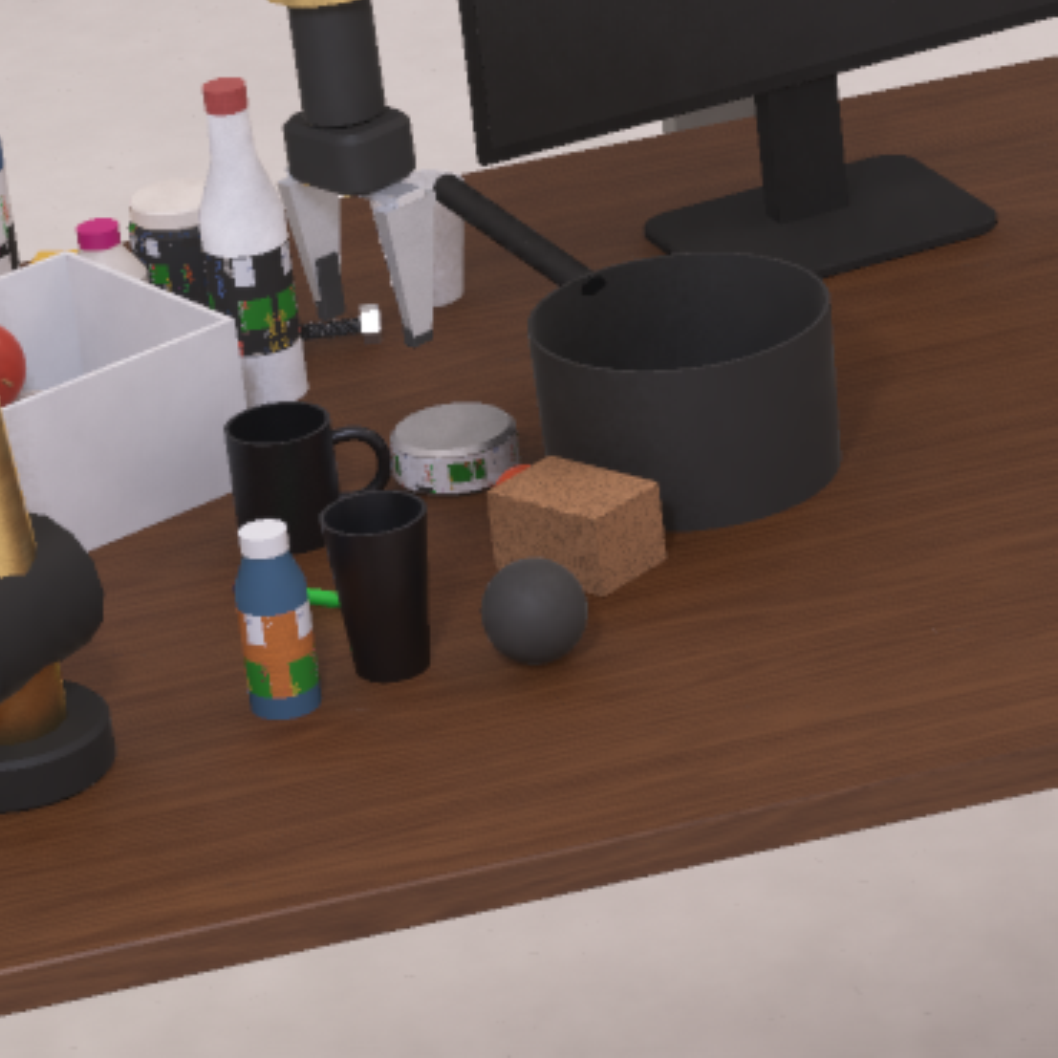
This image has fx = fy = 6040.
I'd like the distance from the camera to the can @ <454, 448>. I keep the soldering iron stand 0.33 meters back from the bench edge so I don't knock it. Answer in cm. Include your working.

Actual size ≈ 8.4 cm
Edges: (392, 459), (517, 441)
Apparent size = √((517 - 392)² + (459 - 441)²) = 126 px
Depth = focal length × actual size / apparent size = 6040 × 8.4 / 126 = 402.7 cm
